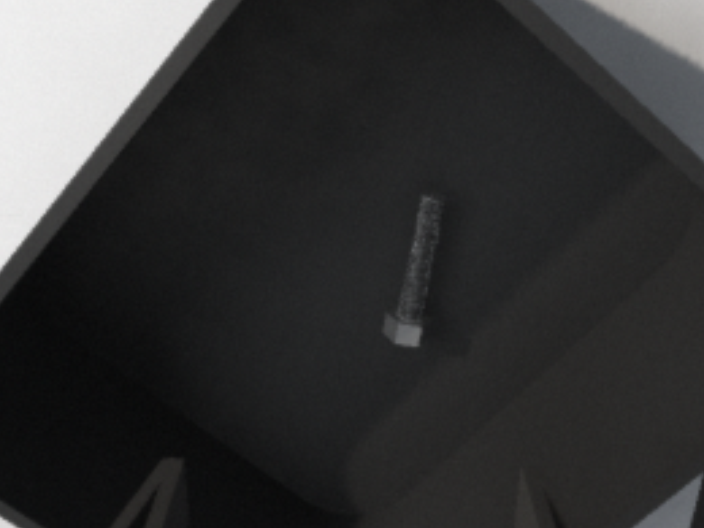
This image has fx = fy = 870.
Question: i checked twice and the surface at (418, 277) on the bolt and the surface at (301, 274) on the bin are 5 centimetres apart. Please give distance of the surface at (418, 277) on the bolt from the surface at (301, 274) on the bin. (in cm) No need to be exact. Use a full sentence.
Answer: The vector from the surface at (418, 277) on the bolt to the surface at (301, 274) on the bin has a length of 5 centimetres.

